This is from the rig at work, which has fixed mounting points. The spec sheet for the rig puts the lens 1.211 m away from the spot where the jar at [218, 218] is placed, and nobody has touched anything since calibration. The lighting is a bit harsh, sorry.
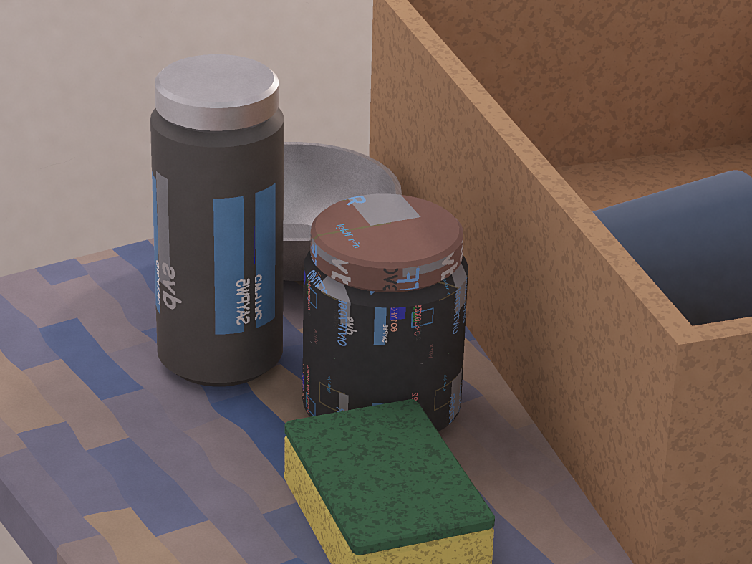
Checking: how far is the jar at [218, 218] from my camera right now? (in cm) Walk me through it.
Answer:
Distance ≈ 121.1 cm, as given
So the depth is 121.1 cm.
